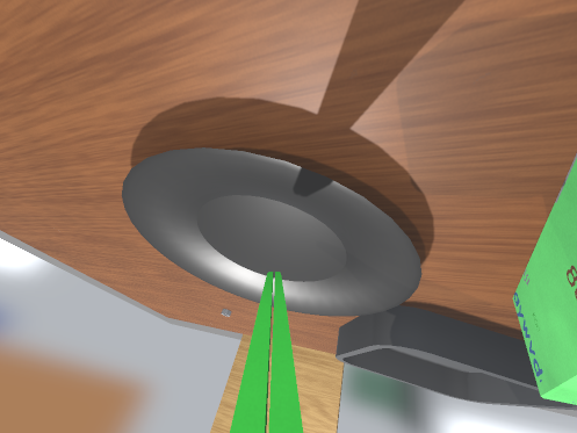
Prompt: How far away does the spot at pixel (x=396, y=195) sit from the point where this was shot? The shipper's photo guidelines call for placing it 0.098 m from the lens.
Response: 0.111 m

